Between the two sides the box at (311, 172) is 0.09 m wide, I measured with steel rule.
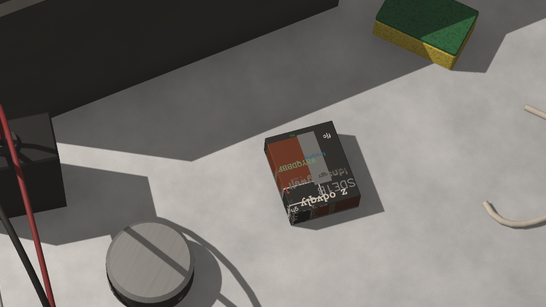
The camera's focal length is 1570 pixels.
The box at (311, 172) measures 0.09 m across.
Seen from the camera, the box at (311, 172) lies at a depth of 1.85 m.
